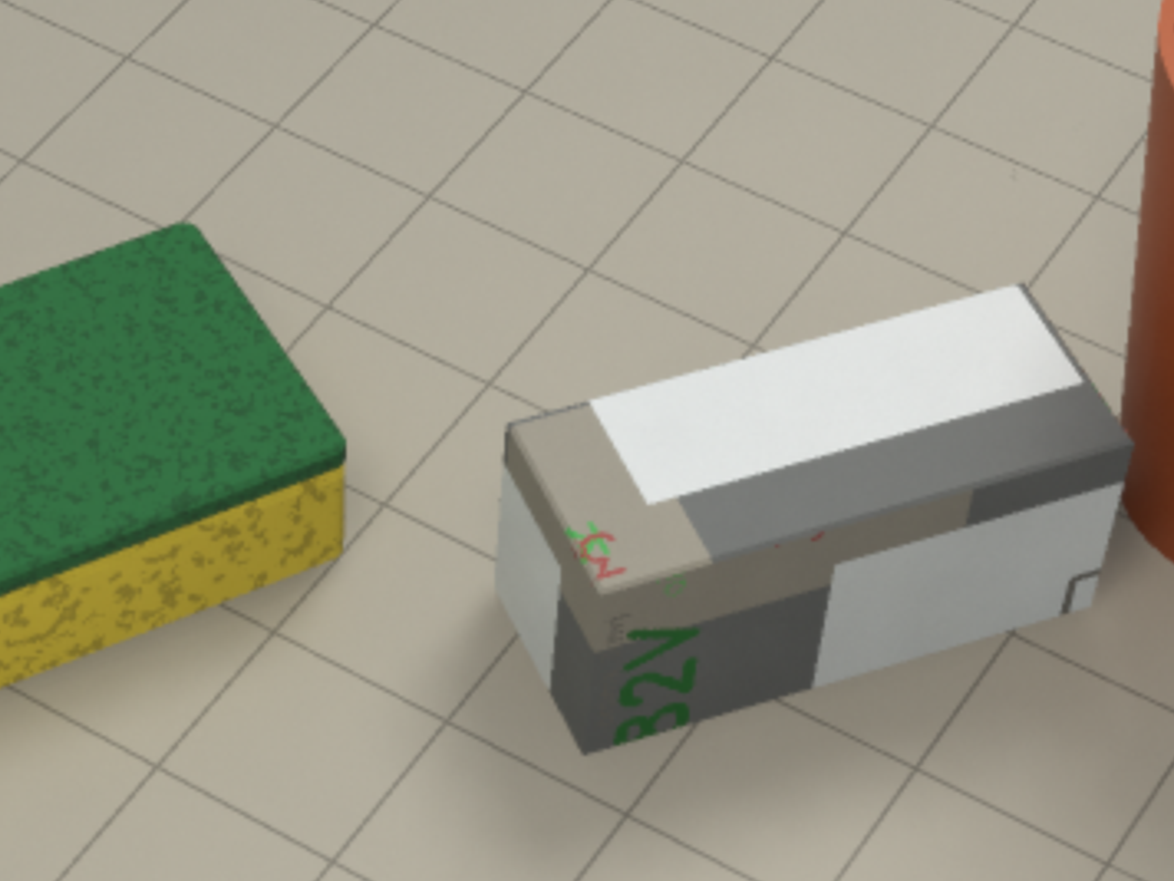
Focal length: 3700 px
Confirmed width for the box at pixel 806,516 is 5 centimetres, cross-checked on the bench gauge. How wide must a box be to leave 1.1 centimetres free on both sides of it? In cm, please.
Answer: 7.2 centimetres
